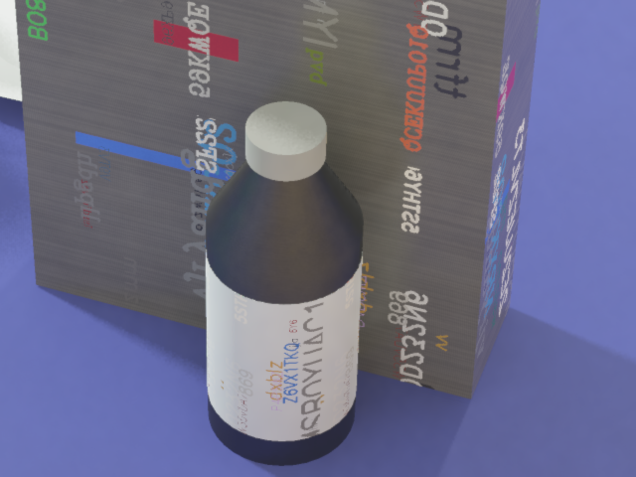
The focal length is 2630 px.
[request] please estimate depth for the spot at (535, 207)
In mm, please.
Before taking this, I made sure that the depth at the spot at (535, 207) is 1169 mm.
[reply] 1169 mm
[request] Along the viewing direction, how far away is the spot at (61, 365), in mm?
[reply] about 1093 mm
